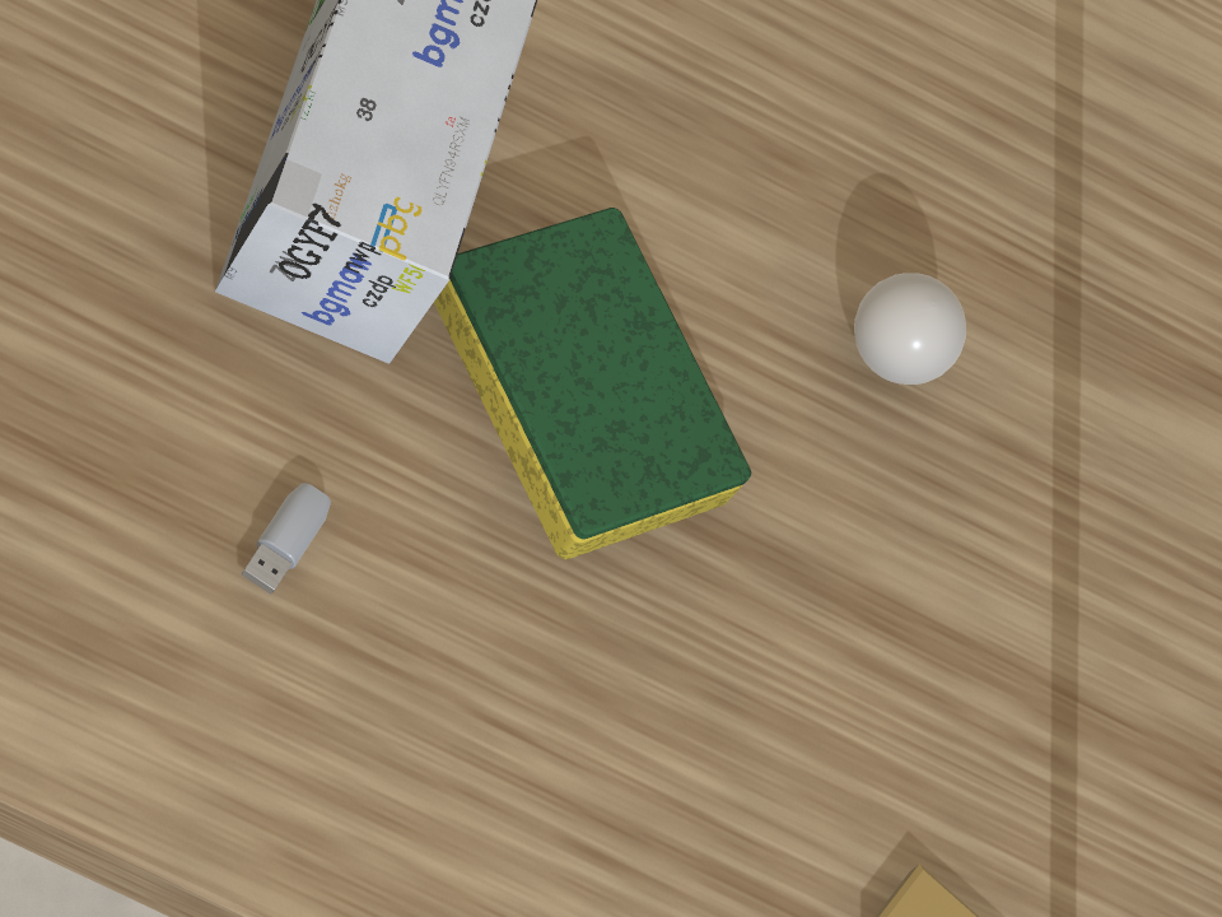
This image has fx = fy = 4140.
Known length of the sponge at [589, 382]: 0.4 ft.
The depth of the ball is 5.2 ft.
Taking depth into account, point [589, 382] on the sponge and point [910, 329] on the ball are 0.4 ft apart.
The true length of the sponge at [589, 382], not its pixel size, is 0.4 ft.
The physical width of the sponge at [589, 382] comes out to 0.3 ft.
